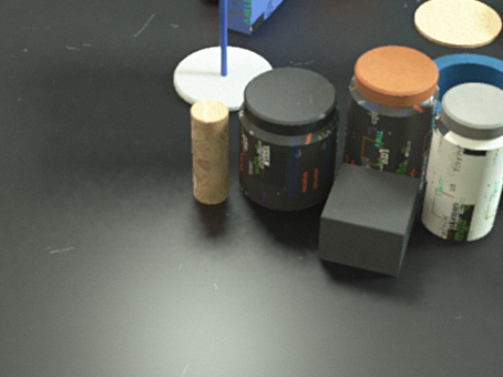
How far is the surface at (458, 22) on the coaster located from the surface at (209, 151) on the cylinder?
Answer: It comes to 0.371 m.
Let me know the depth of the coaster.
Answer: Depth: 1.062 m.
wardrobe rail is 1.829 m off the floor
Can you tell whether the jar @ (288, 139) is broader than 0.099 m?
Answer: no
